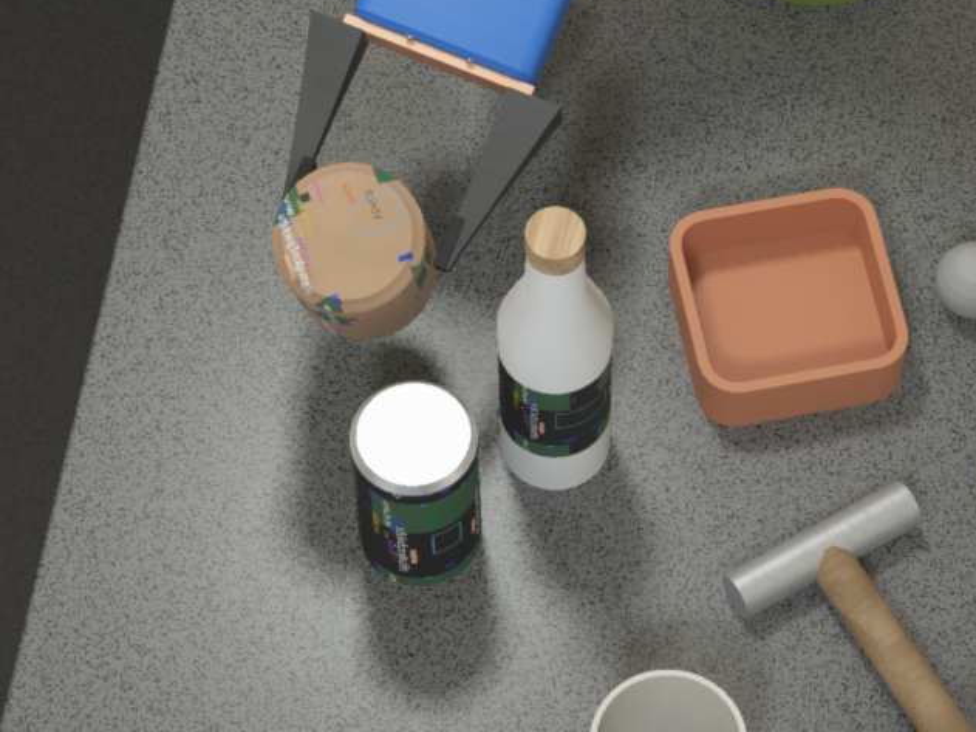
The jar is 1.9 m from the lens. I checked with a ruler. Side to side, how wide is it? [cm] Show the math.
Depth ≈ 190.0 cm (given)
Endpoints: (294, 292), (418, 209)
Span in the image = √((418 - 294)² + (292 - 209)²) = 149 px
Focal length ≈ 3750 px
Real span = depth × span in the image / focal length = 190.0 × 149 / 3750 = 7.5 cm
